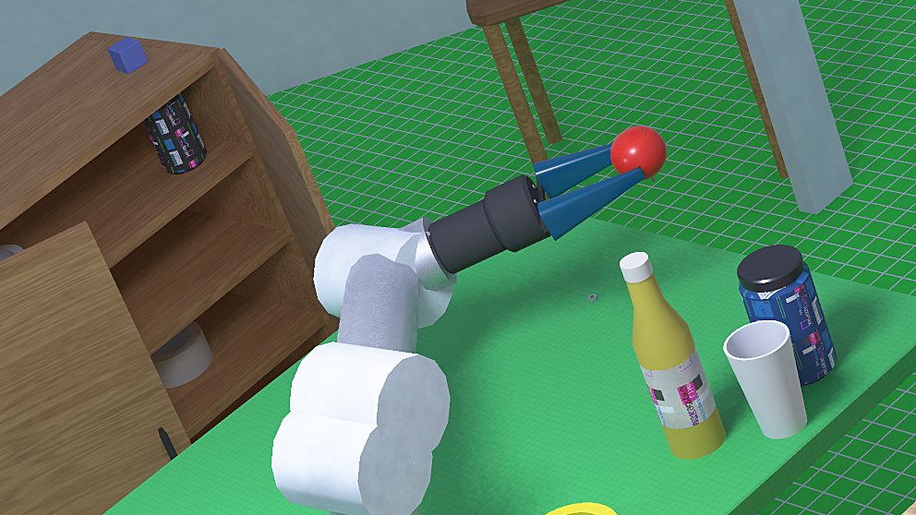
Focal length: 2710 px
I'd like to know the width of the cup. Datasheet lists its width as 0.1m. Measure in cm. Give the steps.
Real size: about 10.0 cm (your figure)
Answer: 10.0 cm
